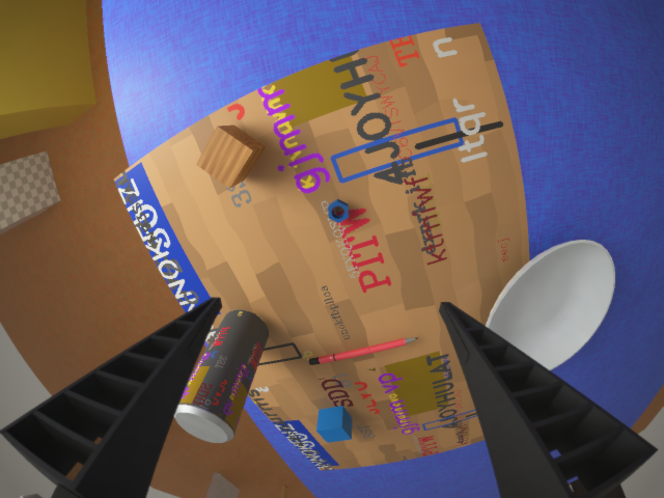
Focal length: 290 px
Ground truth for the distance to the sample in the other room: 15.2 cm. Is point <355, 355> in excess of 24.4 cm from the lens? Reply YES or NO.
YES.

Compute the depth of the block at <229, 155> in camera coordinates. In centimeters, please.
19.5 cm.

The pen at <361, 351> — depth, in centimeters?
29.7 cm.

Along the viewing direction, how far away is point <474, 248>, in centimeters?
24.7 cm.

